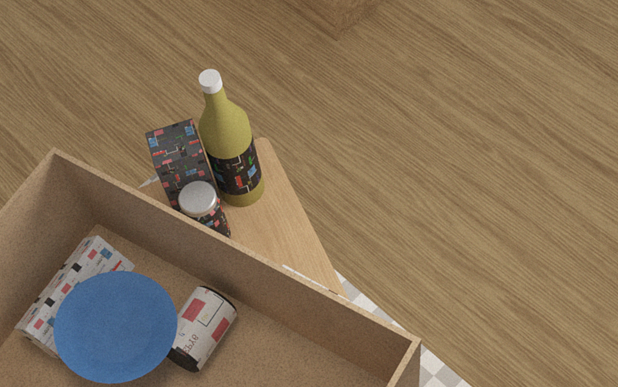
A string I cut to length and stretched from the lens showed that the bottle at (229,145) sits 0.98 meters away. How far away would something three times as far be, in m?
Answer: 2.94 meters
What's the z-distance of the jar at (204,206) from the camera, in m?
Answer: ~0.99 meters
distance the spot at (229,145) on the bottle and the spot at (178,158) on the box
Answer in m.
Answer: ~0.06 meters
